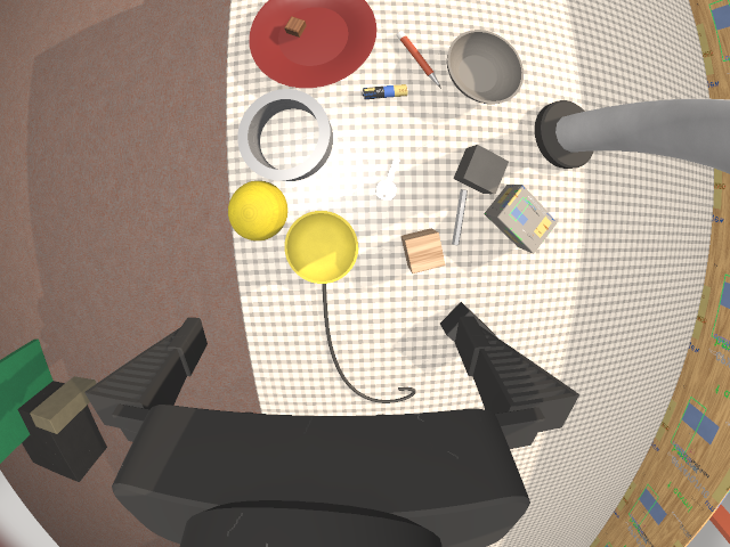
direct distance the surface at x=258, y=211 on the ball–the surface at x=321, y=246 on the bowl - 9.6 cm
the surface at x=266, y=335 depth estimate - 42.9 cm
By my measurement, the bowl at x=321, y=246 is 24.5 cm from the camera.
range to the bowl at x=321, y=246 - 24.5 cm
